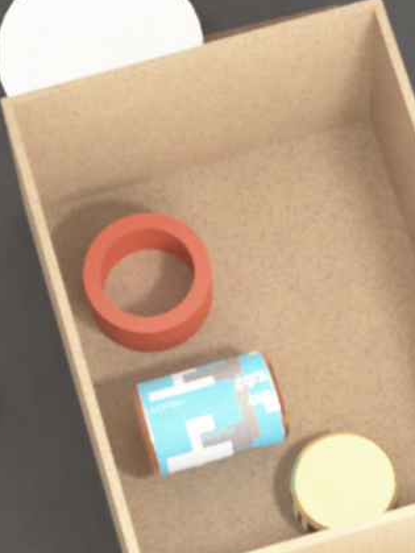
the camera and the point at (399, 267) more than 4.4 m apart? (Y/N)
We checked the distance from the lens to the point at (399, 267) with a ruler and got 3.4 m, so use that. N
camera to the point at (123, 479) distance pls The depth is 3.3 m.
